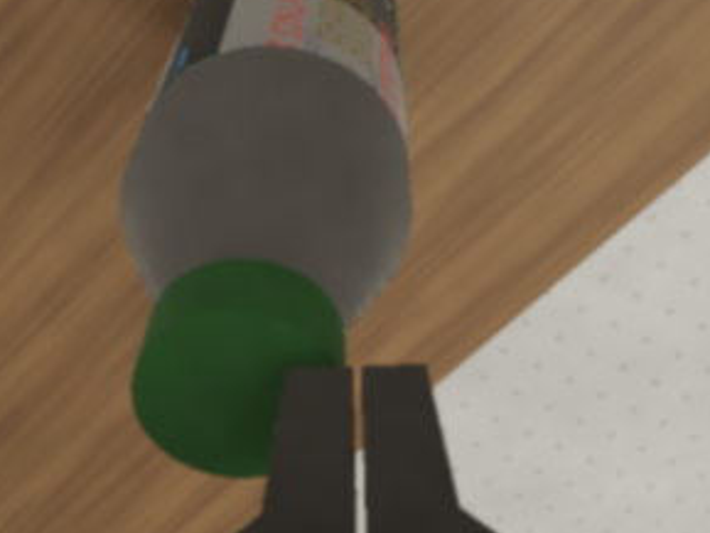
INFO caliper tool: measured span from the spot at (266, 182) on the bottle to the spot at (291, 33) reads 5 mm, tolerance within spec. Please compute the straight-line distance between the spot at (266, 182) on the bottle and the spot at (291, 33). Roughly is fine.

That 5 mm doesn't fit this picture. I'd estimate 5 centimeters.

